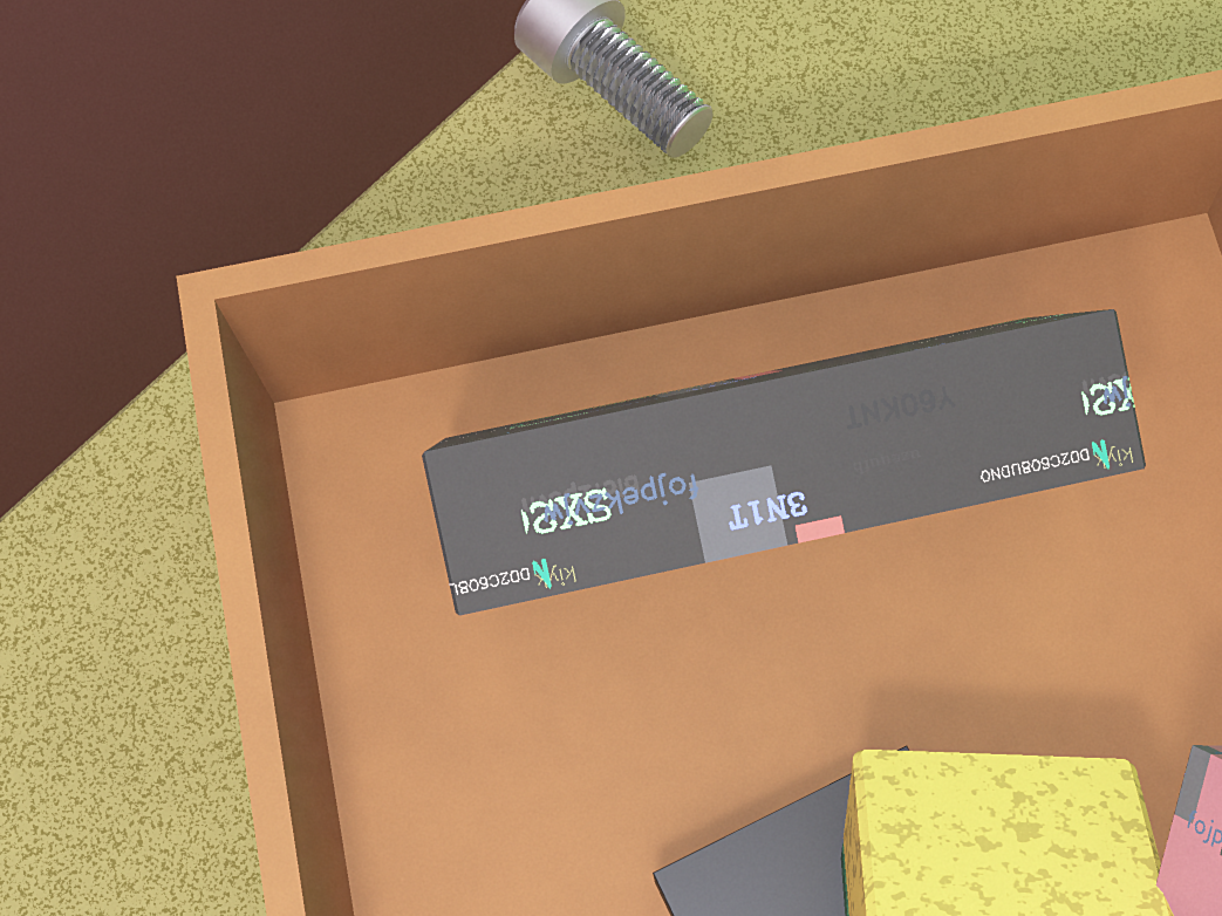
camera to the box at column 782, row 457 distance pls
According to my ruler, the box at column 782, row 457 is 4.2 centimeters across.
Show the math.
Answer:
Actual span = 4.2 cm (your figure)
Edge pixels: (766, 371), (802, 542)
Apparent span = √((802 − 766)² + (542 − 371)²) = 175 px
Focal length ≈ 2010 px
Distance = focal length × actual span / apparent span = 2010 × 4.2 / 175 = 48.2 cm
